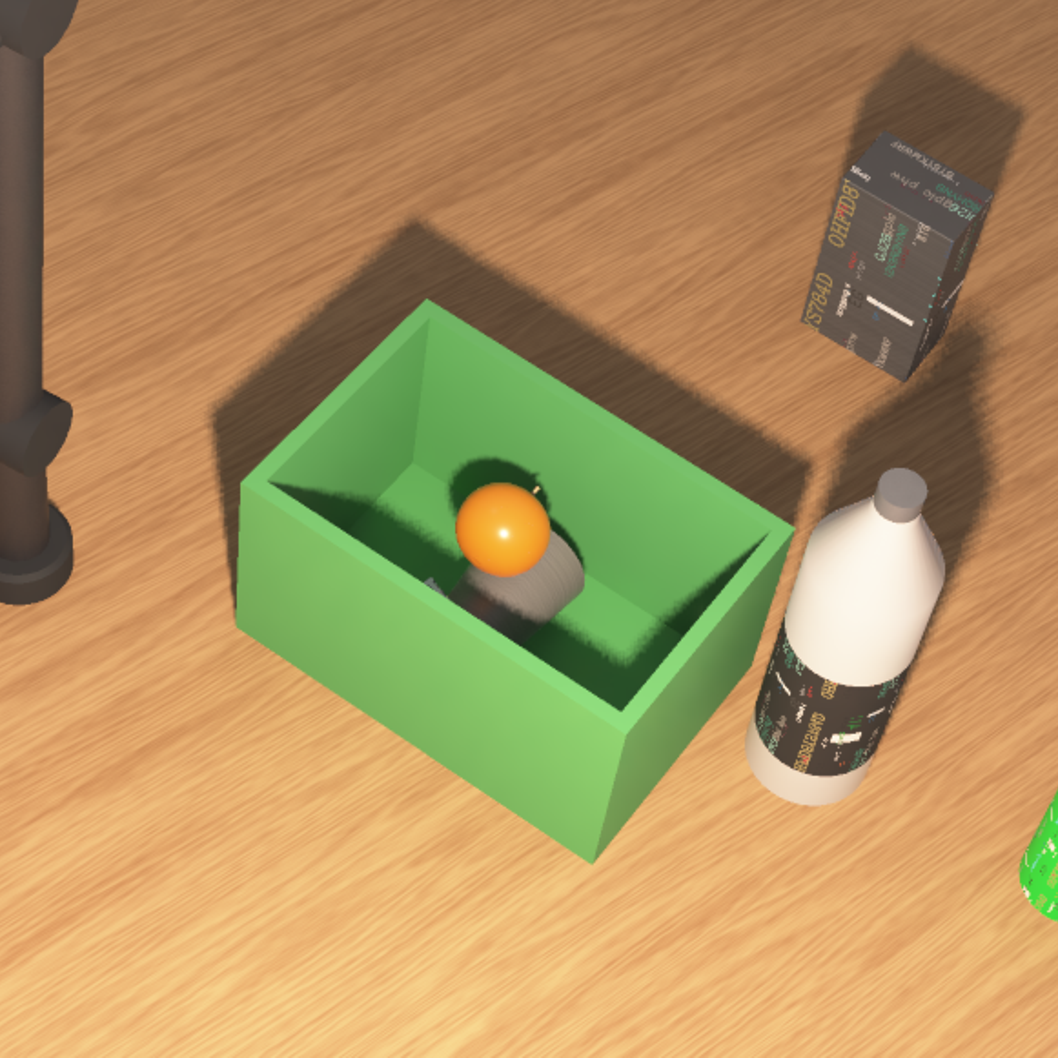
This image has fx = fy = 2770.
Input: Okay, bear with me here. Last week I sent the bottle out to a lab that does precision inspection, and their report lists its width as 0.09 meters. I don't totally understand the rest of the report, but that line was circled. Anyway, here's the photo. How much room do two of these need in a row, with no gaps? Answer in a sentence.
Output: That would be 0.18 meters.
